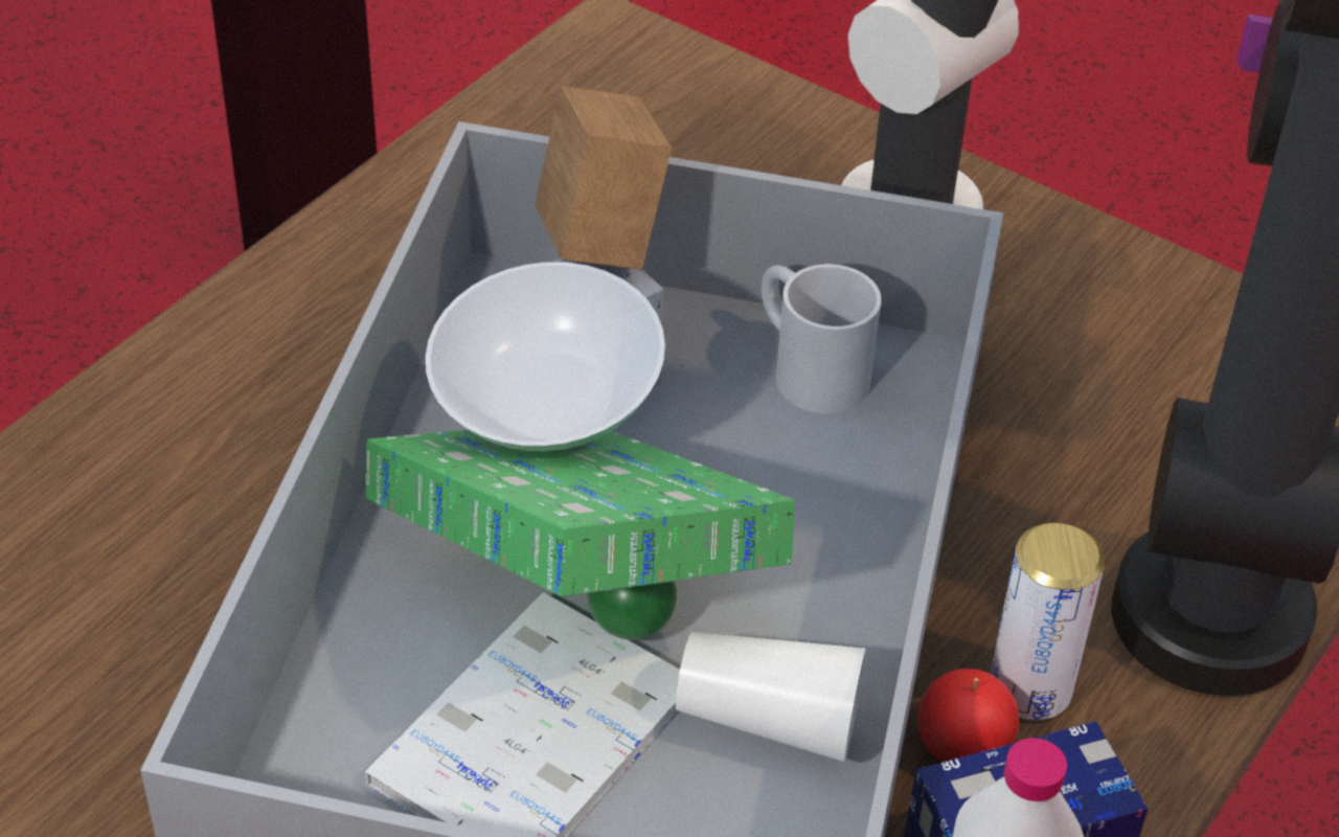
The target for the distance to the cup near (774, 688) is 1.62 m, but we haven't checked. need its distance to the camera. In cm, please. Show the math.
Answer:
Real size ≈ 10.8 cm
Opposite edges: (680, 670), (855, 705)
Size in the image = √((855 - 680)² + (705 - 670)²) = 178 px
Focal length ≈ 2260 px
Depth = focal length × real size / size in the image = 2260 × 10.8 / 178 = 137.1 cm
